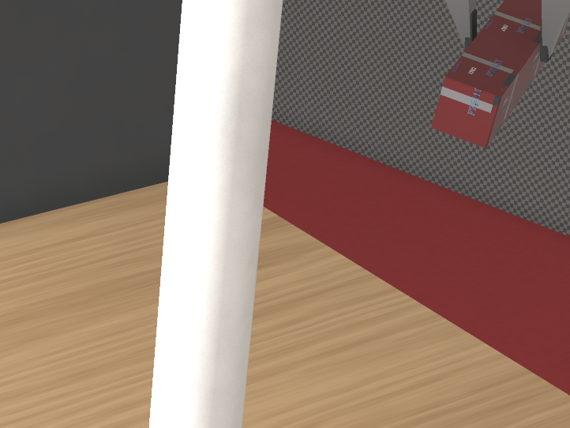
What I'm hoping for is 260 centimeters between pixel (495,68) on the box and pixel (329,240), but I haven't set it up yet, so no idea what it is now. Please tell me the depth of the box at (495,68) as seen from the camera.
About 136.4 centimeters.
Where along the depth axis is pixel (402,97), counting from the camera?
About 400.5 centimeters.
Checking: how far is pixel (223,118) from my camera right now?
About 109.2 centimeters.
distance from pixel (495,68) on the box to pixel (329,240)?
About 239.9 centimeters.
